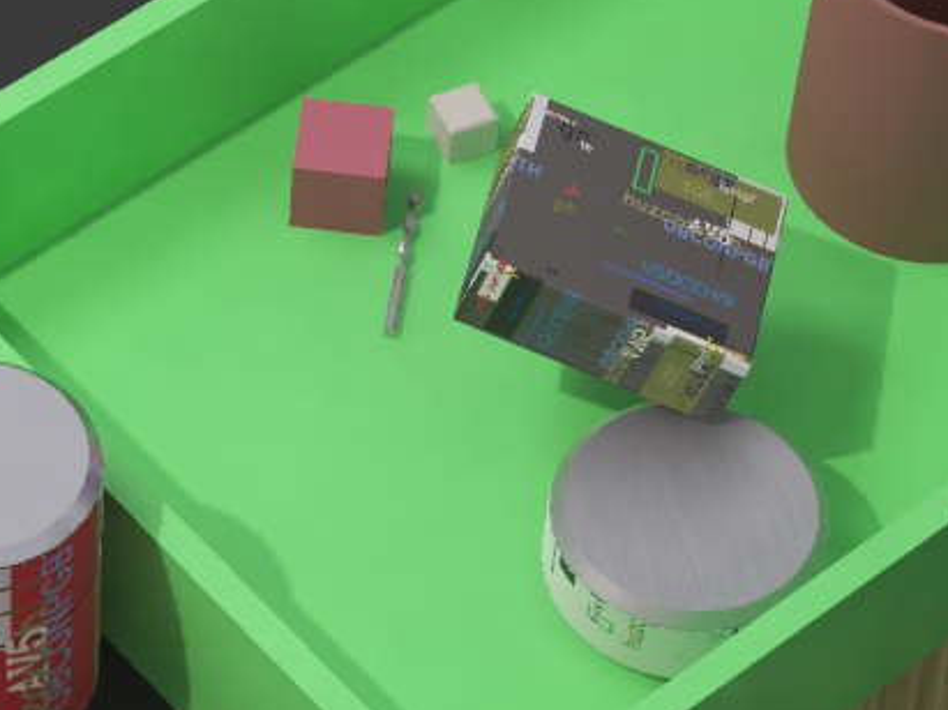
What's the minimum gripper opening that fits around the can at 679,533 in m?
0.09
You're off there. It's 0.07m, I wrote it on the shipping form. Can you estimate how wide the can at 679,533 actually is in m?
0.07
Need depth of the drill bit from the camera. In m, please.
1.27
